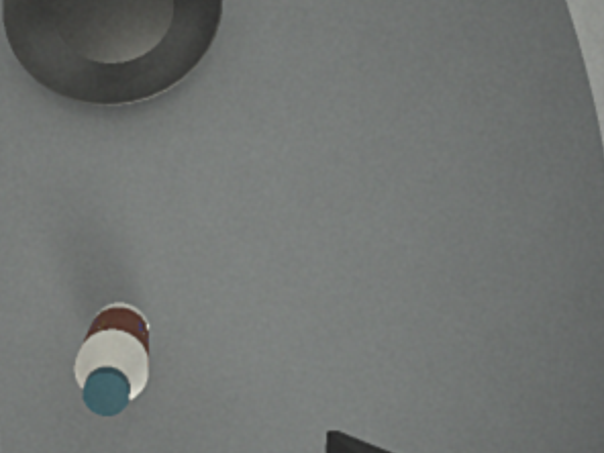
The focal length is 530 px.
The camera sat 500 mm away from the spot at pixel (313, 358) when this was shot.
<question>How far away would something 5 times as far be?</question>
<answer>2500 mm</answer>
